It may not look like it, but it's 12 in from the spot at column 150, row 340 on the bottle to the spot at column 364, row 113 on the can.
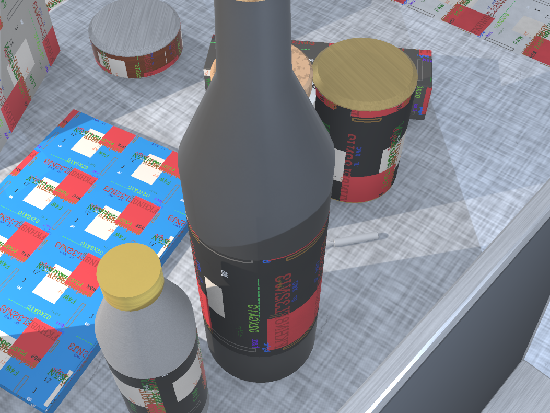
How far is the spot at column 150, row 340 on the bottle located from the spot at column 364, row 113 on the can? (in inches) 12
